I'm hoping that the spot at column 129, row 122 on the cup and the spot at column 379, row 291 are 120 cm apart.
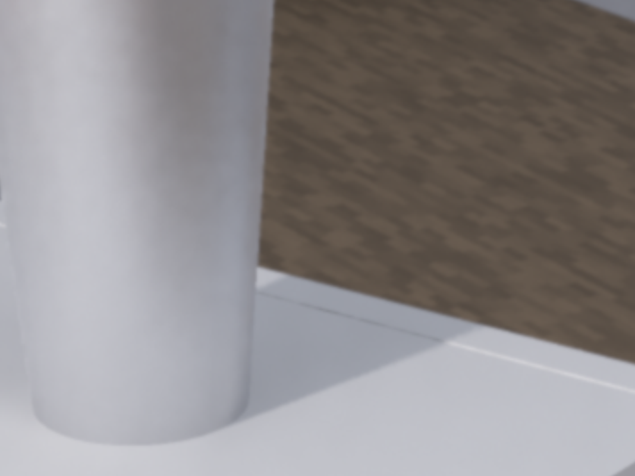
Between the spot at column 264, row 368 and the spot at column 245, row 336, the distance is 3.2 cm.
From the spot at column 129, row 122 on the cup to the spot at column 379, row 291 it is 252.4 cm.
